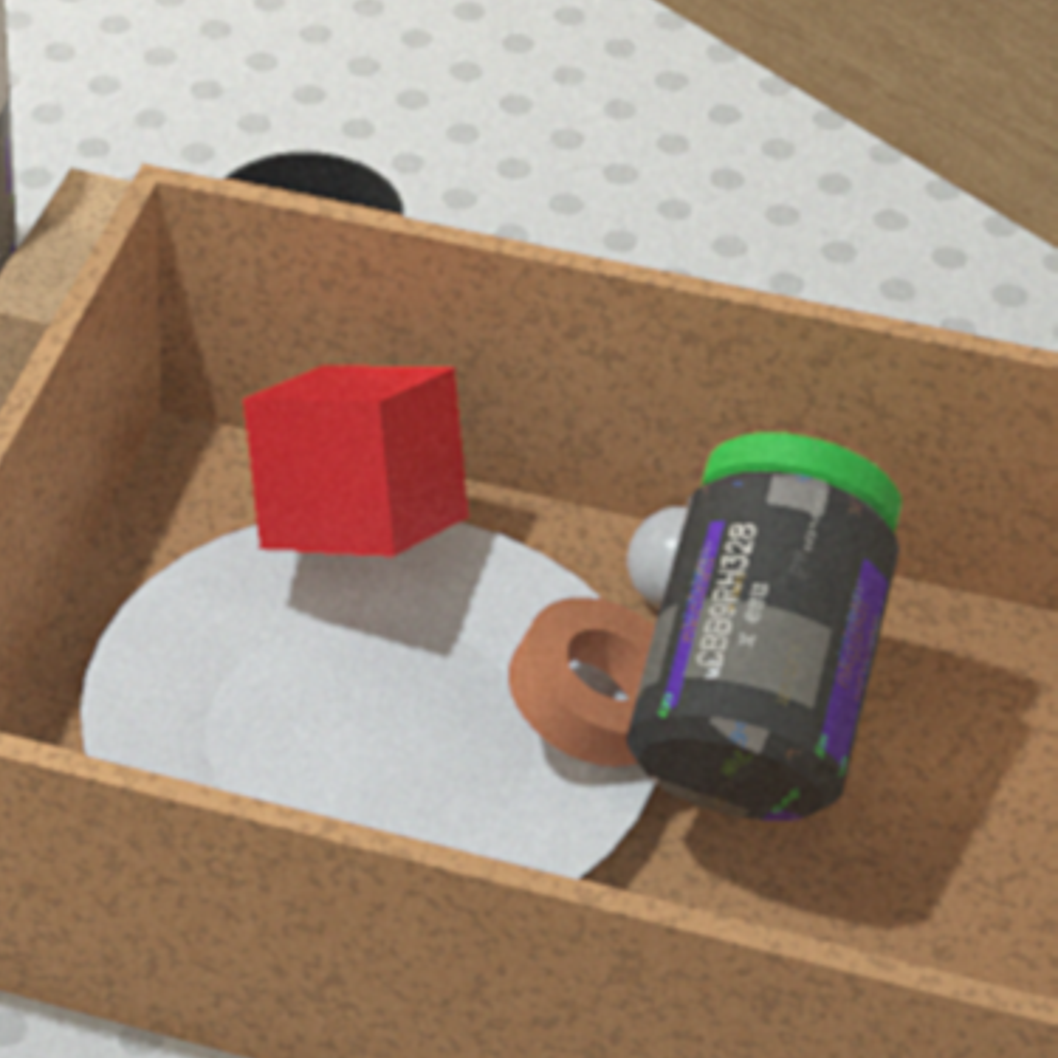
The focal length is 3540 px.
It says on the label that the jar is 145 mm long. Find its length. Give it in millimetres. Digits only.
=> 145
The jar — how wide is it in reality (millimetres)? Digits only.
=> 82
